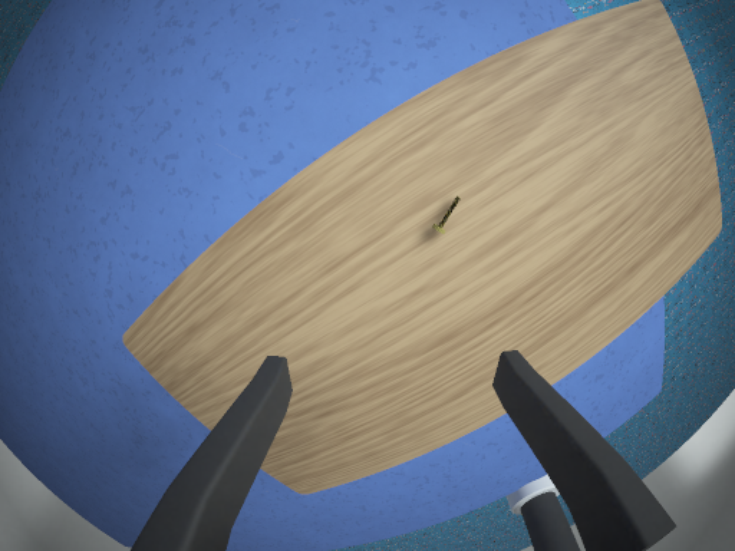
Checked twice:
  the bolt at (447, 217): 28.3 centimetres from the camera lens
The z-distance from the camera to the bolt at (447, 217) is 28.3 centimetres.
